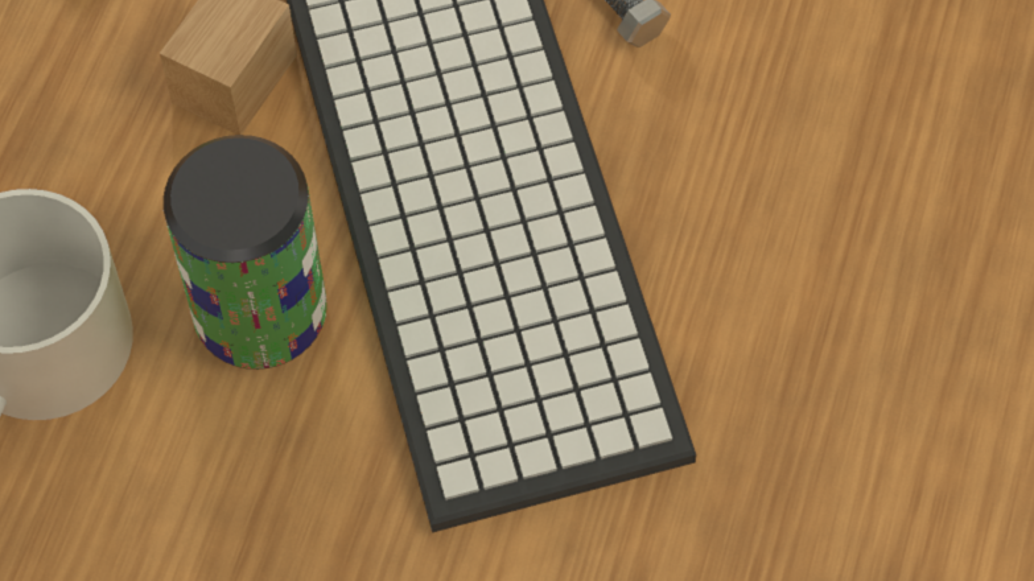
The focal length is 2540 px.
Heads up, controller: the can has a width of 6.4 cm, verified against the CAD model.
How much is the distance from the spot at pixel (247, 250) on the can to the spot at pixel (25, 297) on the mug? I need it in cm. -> Straight line: 17.4 cm.
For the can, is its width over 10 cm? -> no
